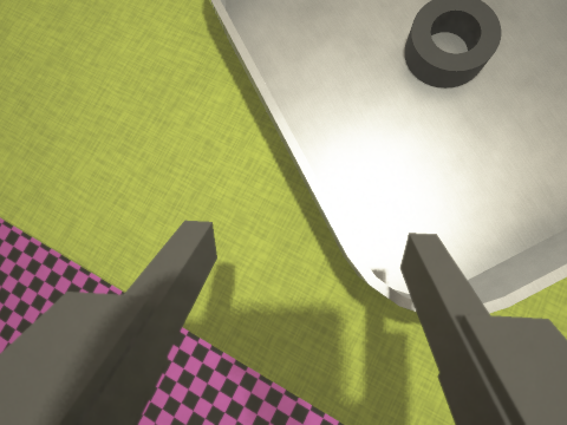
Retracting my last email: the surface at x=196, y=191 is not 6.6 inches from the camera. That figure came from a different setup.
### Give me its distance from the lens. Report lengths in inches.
8.5 inches.

